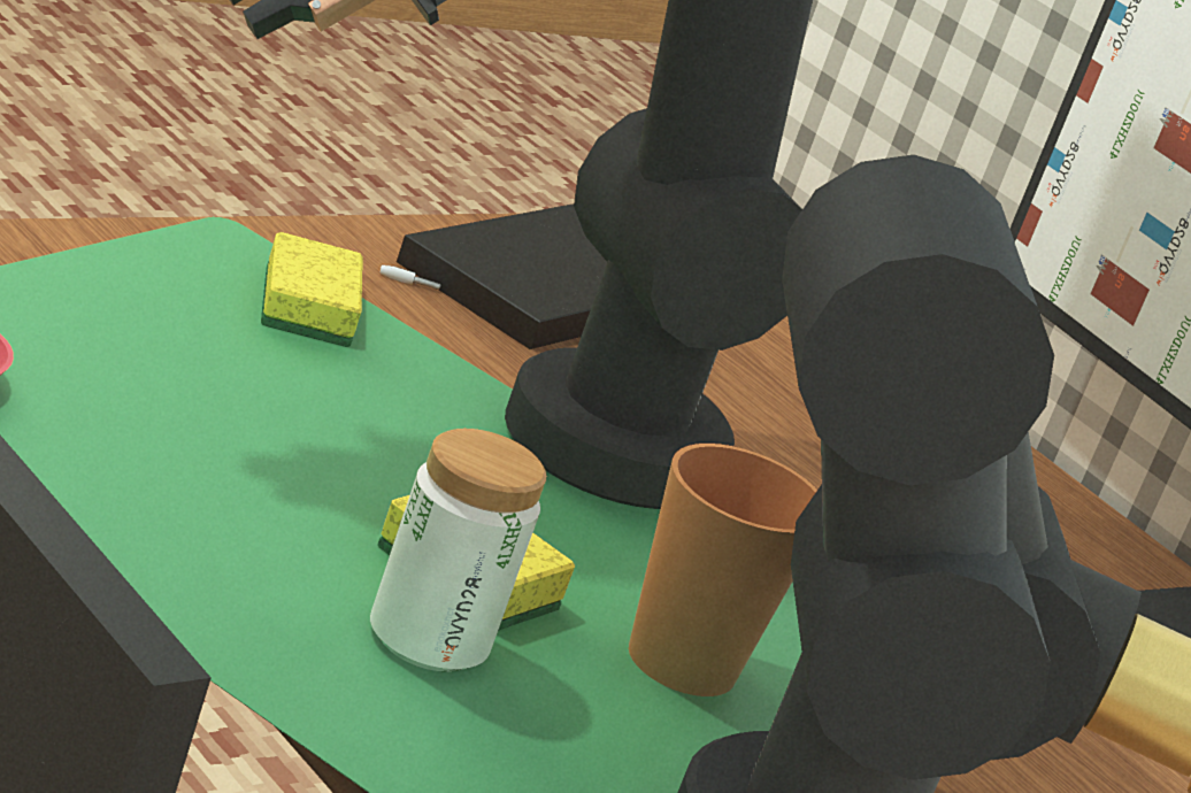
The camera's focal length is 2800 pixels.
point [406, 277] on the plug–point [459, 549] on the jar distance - 1.5 ft
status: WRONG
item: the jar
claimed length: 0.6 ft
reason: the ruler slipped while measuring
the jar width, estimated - 0.2 ft
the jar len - 0.4 ft
